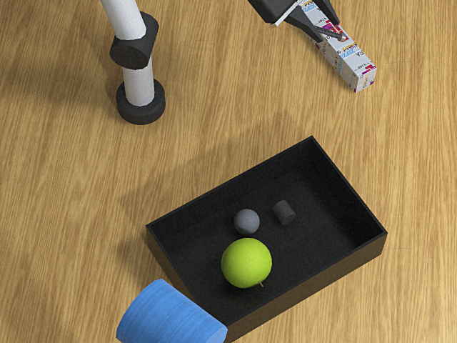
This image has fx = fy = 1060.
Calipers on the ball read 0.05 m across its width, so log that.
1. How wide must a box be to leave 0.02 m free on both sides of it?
0.09 m
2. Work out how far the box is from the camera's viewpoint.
2.31 m
